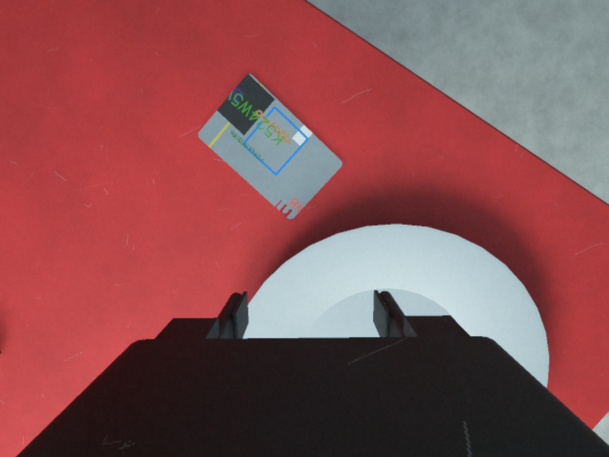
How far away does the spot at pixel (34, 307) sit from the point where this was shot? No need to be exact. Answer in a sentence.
The spot at pixel (34, 307) sits about 23 centimeters away.
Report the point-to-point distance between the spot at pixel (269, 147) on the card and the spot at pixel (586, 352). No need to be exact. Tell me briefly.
28 centimeters
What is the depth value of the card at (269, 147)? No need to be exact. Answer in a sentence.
The depth is 21 centimeters.
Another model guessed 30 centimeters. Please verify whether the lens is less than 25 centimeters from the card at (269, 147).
Yes
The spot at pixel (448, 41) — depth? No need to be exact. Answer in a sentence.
The depth is 80 centimeters.
